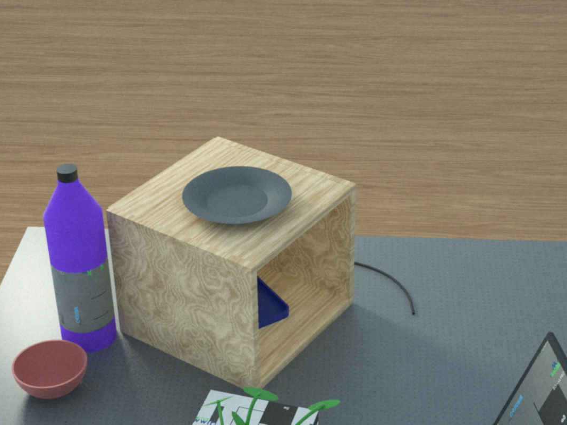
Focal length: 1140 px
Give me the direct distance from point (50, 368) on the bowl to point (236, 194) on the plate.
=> 0.39 m
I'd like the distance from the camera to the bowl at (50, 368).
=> 1.75 m
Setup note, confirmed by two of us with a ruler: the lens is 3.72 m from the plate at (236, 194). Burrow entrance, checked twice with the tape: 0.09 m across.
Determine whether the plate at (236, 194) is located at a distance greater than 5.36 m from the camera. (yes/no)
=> no
